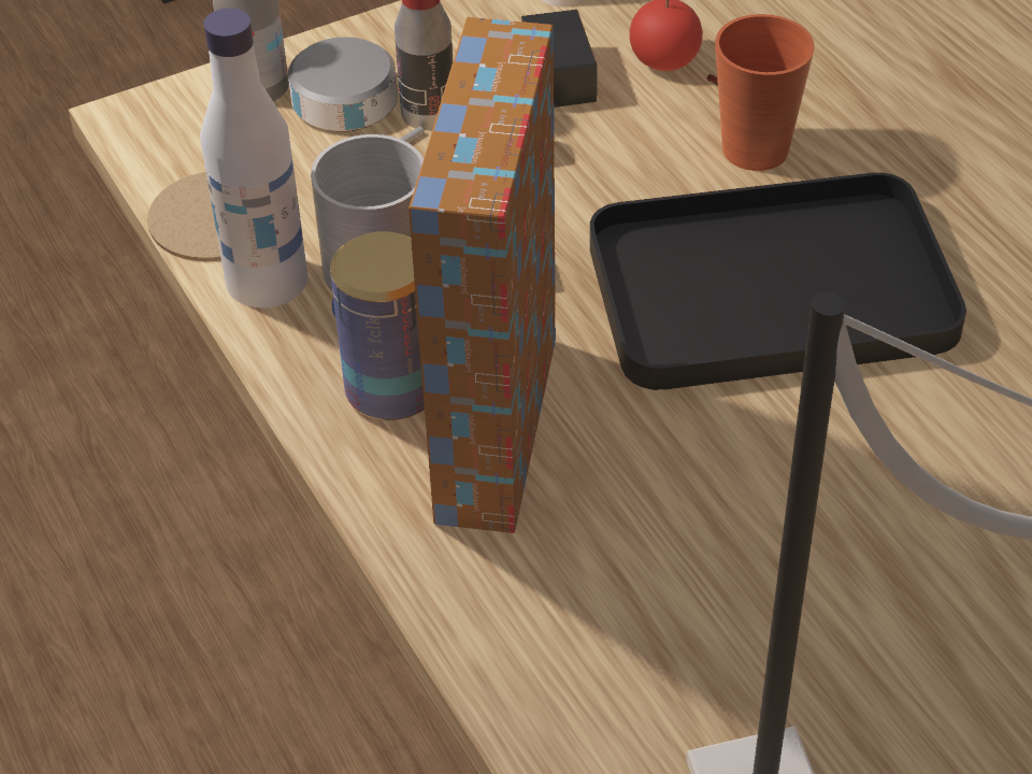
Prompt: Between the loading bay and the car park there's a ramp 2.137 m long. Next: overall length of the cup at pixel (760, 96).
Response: 0.118 m

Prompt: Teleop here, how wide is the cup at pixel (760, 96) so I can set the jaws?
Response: 0.064 m

